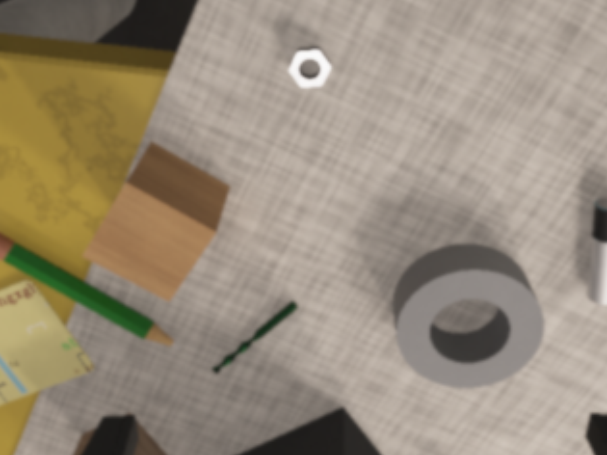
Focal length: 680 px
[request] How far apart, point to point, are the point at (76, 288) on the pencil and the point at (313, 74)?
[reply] 0.135 metres
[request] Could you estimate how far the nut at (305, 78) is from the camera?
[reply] 0.241 metres
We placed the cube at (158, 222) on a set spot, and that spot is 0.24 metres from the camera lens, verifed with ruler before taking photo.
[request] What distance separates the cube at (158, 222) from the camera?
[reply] 0.24 metres
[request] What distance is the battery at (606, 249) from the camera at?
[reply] 0.268 metres
